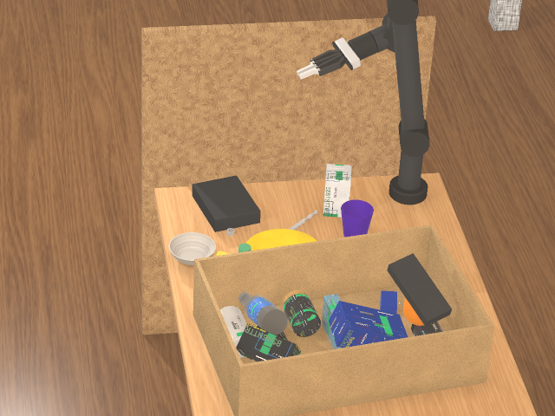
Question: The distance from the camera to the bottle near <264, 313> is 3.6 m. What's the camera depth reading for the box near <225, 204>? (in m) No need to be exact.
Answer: 4.1 m.

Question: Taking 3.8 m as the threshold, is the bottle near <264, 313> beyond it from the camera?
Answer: no

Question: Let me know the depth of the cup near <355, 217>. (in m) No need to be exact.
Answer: It's 4.1 m away.

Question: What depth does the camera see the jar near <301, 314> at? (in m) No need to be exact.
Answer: The depth is 3.8 m.

